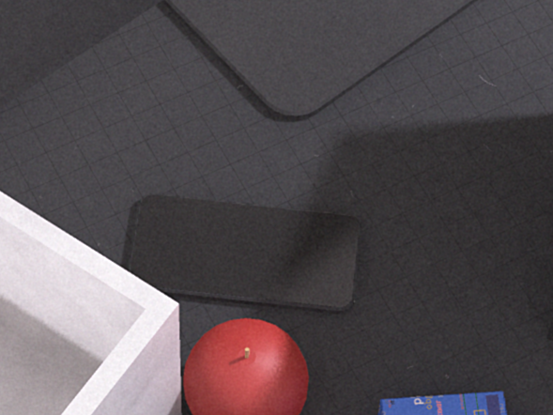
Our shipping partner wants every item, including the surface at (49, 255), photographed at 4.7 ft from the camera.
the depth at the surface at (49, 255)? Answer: 4.1 ft.
